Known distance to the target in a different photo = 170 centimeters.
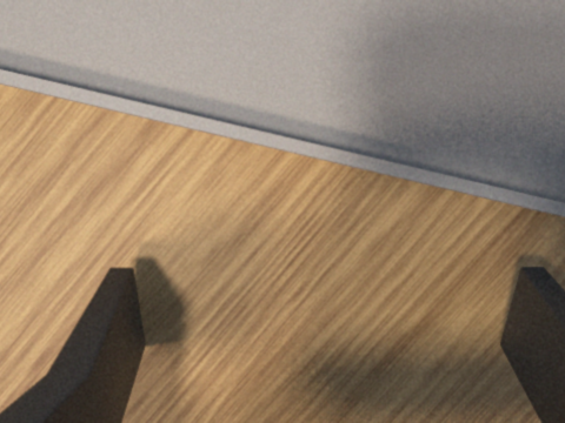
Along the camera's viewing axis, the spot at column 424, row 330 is 11.4 centimeters out.
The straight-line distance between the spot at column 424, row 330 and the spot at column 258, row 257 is 3.9 centimeters.
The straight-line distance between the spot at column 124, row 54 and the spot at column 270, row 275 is 5.3 centimeters.
